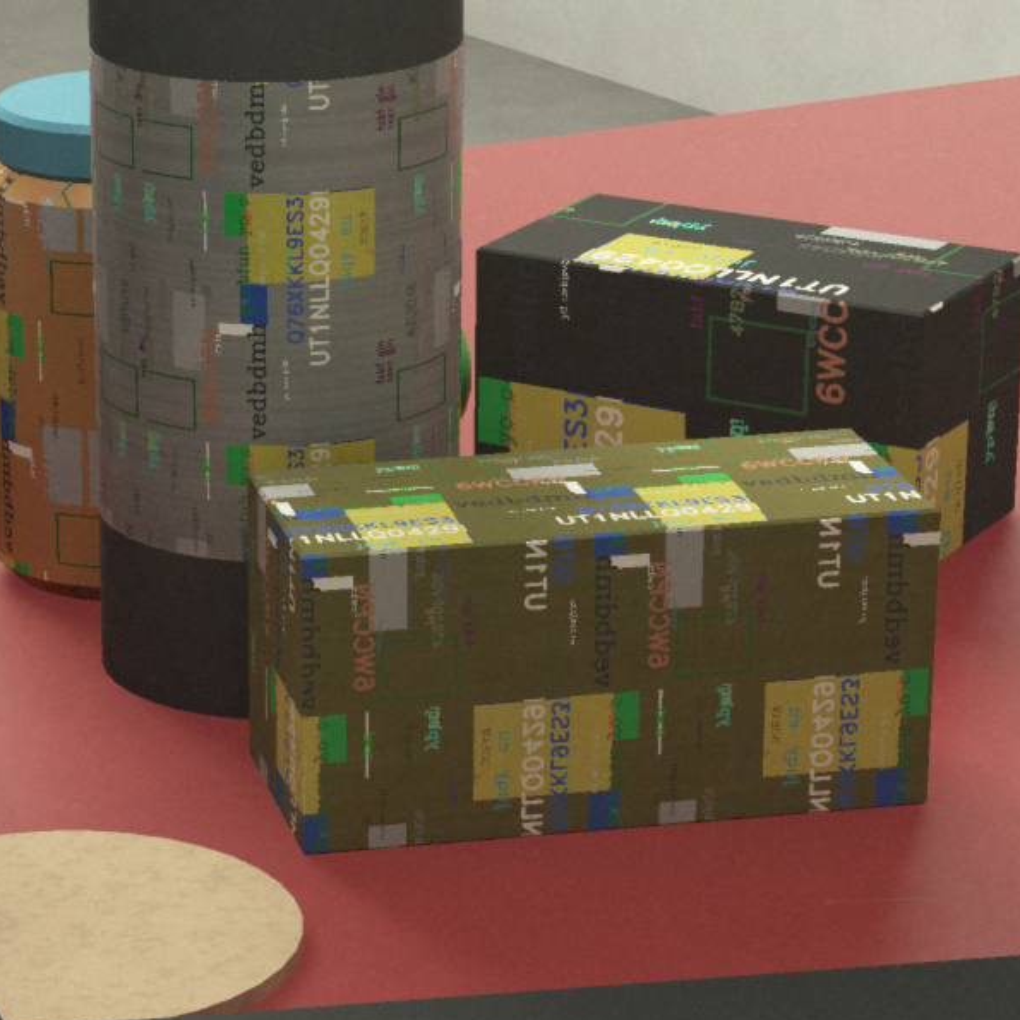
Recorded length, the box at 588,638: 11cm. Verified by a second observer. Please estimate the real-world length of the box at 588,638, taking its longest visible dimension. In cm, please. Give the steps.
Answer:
True span = 11.0 cm (your figure)
Answer: 11.0 cm
